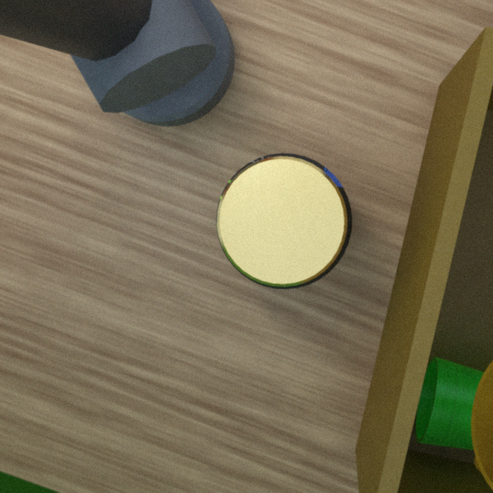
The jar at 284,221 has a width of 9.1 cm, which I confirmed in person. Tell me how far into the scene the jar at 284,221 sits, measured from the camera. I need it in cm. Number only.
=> 47.1
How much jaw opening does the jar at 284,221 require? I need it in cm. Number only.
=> 9.1
